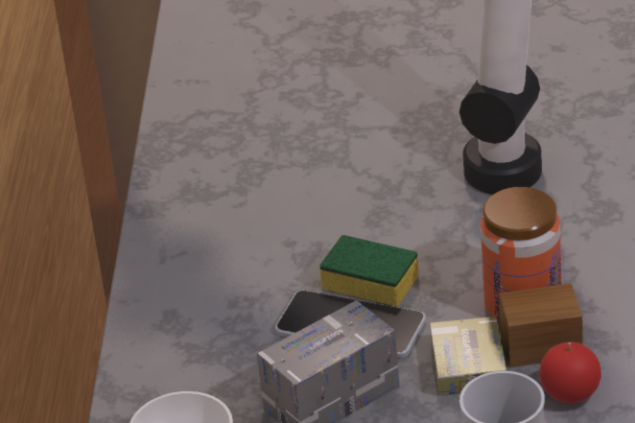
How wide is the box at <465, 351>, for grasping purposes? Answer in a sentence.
It's about 7 cm across.

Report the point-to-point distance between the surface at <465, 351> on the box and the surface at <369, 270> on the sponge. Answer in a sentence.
I'd say 17 cm.

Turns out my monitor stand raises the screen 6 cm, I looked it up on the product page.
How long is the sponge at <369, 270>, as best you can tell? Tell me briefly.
10 cm.

